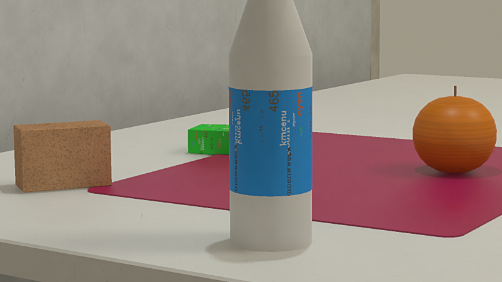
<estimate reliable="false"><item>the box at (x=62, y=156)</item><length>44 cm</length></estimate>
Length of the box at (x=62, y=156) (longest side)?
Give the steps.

Distance from the camera ≈ 107.2 cm
Edges: (14, 159), (110, 153)
Span in pixels = √((110 - 14)² + (159 - 153)²) = 96 px
Focal length ≈ 1190 px
Actual span = distance from the camera · span in pixels / focal length = 107.2 · 96 / 1190 = 8.6 cm
